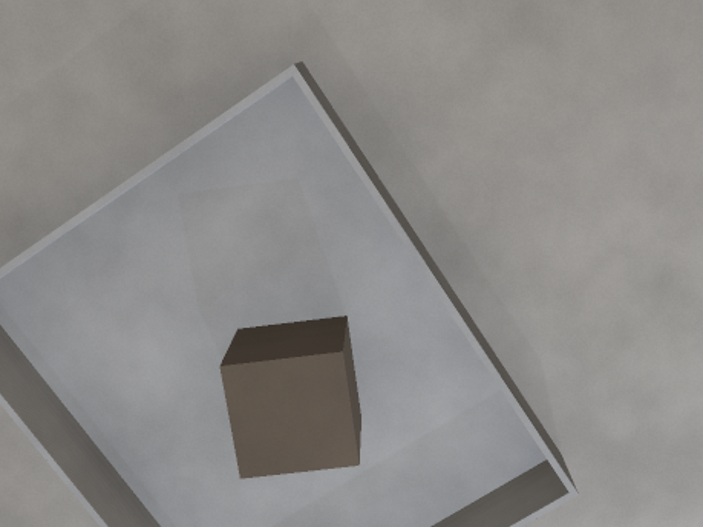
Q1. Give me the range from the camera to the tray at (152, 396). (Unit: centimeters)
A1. 43

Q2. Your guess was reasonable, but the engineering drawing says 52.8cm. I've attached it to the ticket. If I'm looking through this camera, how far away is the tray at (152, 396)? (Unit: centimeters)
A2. 52.8

